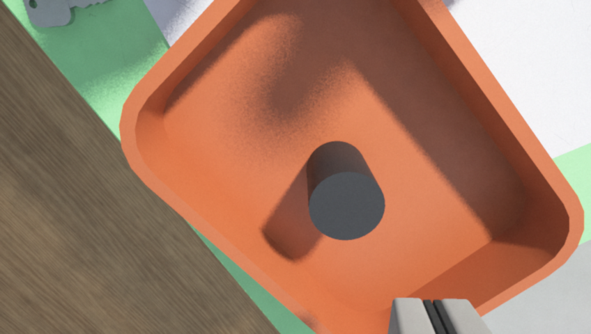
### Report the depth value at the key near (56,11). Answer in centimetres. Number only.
17.1

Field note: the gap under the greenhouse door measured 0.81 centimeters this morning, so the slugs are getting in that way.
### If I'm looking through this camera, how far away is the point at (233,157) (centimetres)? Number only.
19.4

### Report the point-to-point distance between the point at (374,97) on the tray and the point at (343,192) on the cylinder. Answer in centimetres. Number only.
6.2

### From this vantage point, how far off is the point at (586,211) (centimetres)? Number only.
21.1

